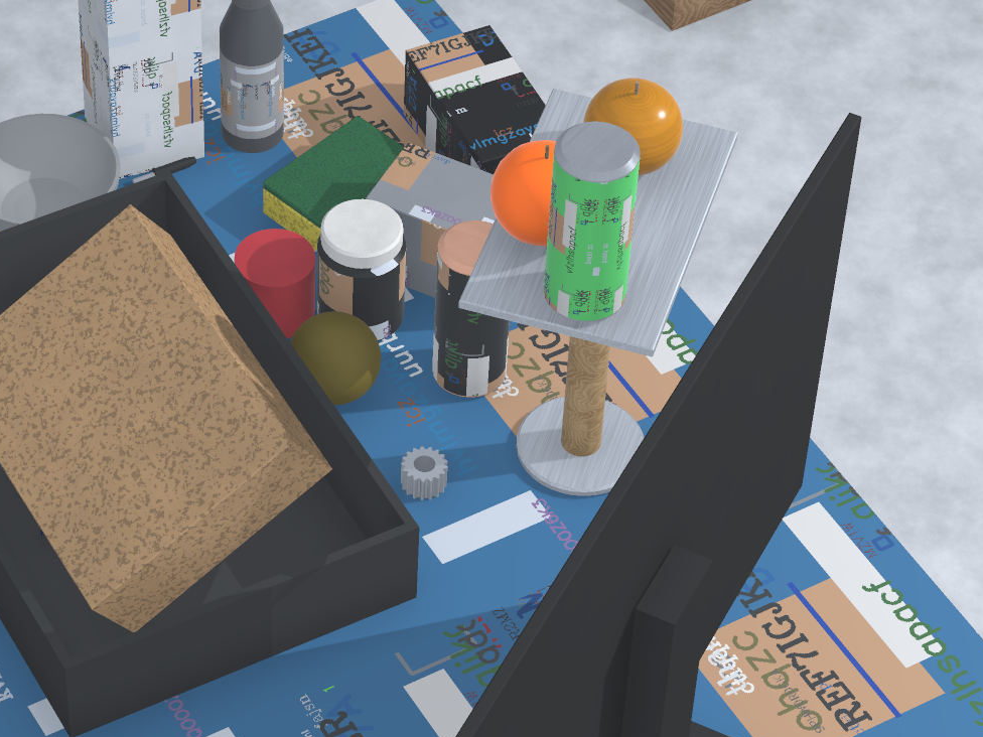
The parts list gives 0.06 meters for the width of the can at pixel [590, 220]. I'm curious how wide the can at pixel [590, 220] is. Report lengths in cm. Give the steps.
Real size: about 6.0 cm, as given
There's nothing to calculate: the width is 6.0 cm.
